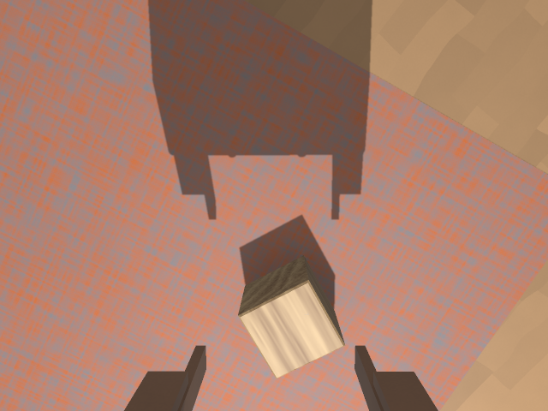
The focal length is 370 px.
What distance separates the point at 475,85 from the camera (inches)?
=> 8.3 in
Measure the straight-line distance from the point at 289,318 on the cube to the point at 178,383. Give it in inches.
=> 3.1 in
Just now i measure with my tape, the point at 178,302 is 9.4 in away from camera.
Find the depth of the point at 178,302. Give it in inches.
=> 9.4 in
